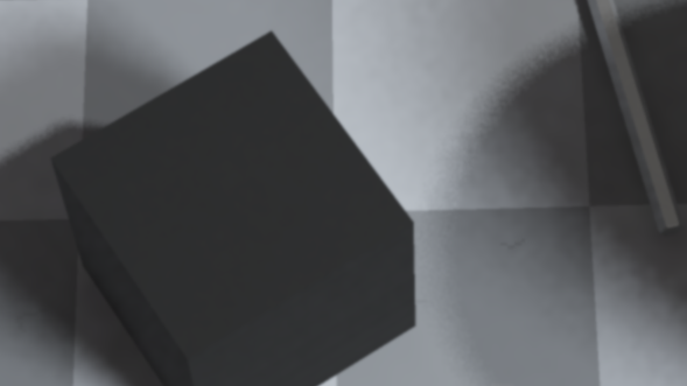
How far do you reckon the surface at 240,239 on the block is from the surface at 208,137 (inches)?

Approx. 0.5 inches.

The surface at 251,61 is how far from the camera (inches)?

Approx. 11.7 inches.

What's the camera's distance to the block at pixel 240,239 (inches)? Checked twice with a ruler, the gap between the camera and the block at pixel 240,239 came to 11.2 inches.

11.2 inches.

